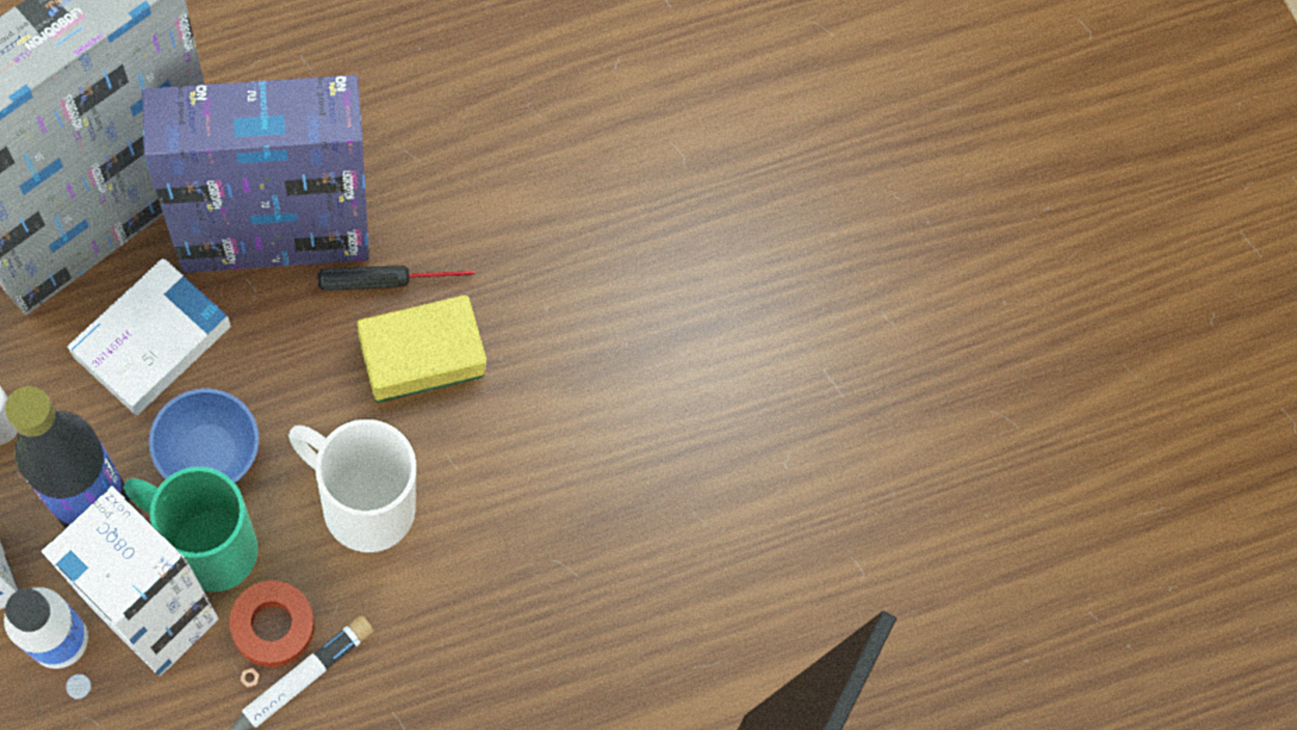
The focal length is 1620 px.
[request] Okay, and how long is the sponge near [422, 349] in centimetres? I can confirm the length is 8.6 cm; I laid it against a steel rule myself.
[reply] 8.6 cm
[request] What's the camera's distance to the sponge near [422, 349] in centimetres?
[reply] About 118.2 cm
